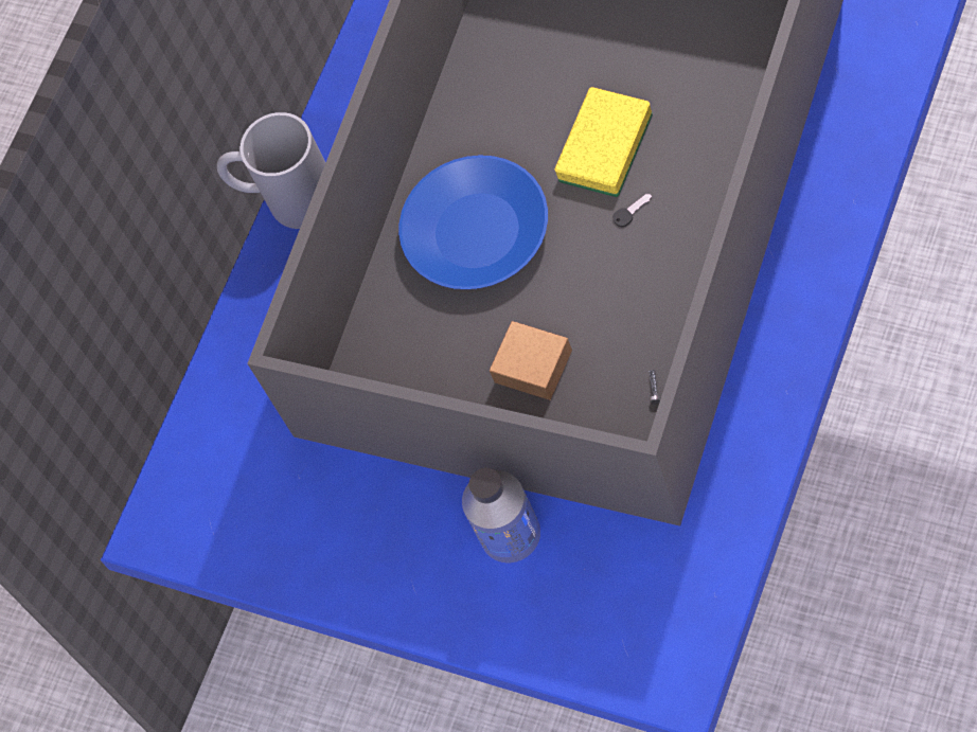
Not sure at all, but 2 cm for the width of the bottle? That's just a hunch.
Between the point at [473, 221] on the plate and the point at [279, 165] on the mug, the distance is 21 cm.
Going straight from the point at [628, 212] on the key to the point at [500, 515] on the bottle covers 38 cm.
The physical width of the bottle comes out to 6 cm.
